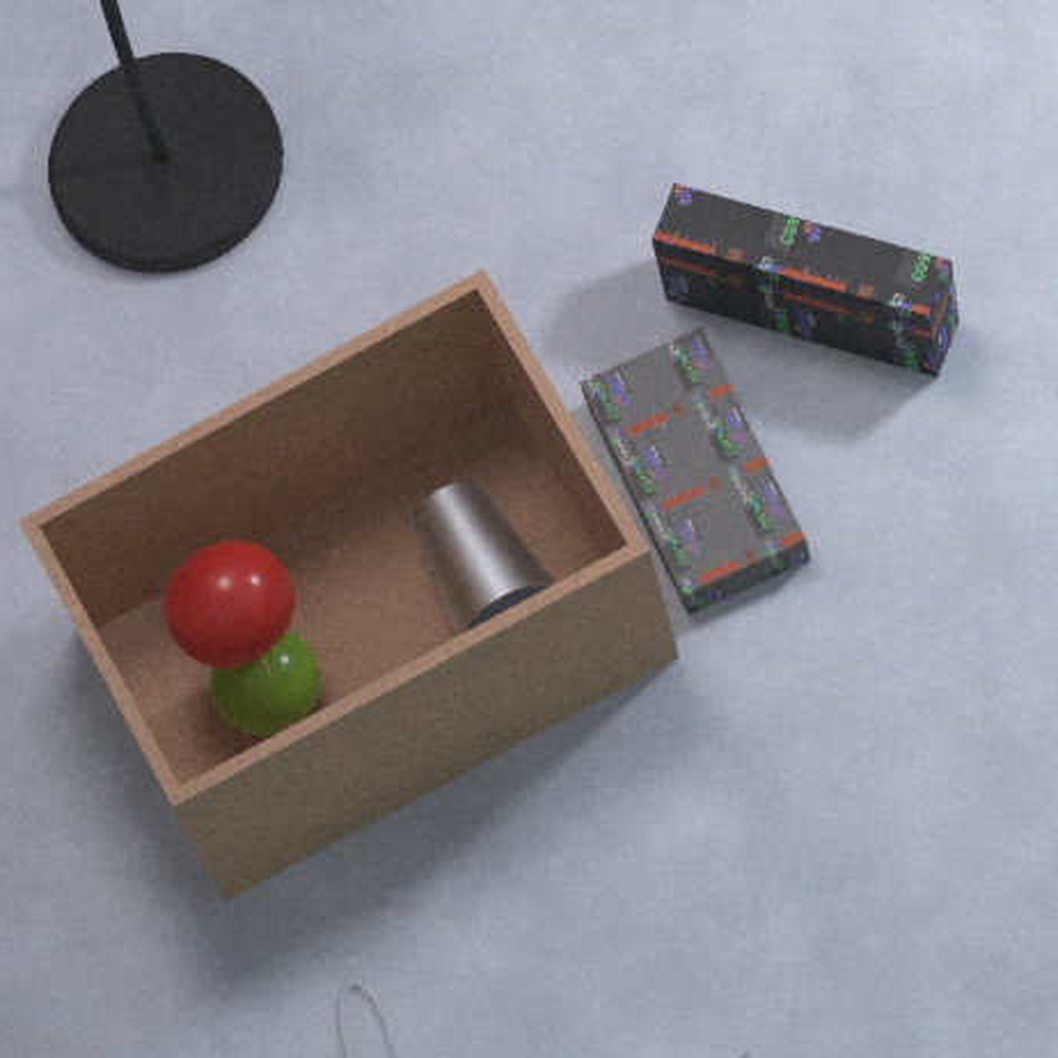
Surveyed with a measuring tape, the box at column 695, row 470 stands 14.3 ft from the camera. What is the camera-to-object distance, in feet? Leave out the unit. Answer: 14.3
